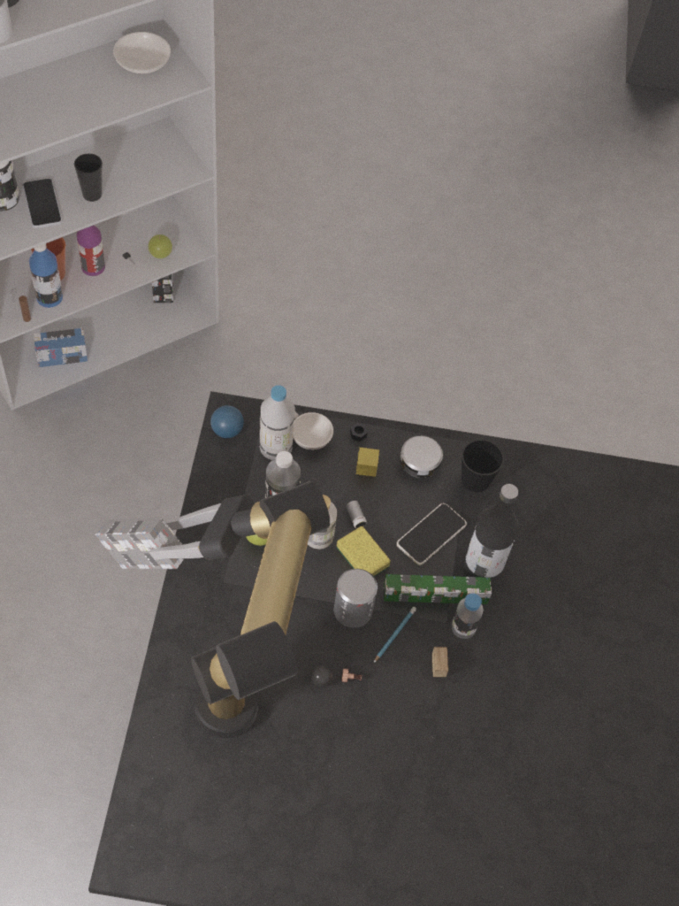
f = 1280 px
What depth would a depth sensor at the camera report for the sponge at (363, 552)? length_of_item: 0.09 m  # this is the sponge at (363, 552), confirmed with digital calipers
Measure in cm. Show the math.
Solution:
True size ~ 9.0 cm (from the question)
Endpoints: (348, 535), (379, 573)
Apparent size = sqrt((379 - 348)**2 + (573 - 535)**2) = 49 px
Distance = focal length * true size / apparent size = 1280 * 9.0 / 49 = 235.1 cm
